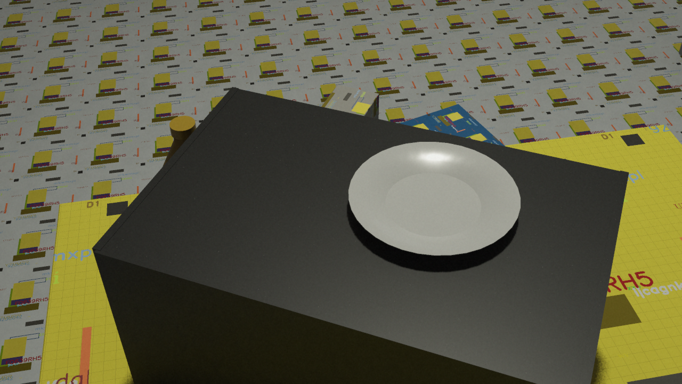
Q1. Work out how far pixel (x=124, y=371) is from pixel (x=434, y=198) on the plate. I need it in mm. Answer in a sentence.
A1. Measured in 3D, the distance from pixel (x=434, y=198) on the plate to pixel (x=124, y=371) is 428 millimeters.

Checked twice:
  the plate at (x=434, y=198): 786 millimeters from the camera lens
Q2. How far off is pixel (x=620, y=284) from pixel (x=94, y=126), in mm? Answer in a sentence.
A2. A string stretched from pixel (x=94, y=126) to pixel (x=620, y=284) would measure 1888 millimeters.

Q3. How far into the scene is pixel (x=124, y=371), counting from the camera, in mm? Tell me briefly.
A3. The camera sees pixel (x=124, y=371) at a depth of 933 millimeters.

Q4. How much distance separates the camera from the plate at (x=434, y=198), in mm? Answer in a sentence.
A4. The range from the camera to the plate at (x=434, y=198) is 786 millimeters.

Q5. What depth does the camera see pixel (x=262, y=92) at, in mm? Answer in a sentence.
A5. Relative to the camera, pixel (x=262, y=92) sits at a depth of 2629 millimeters.

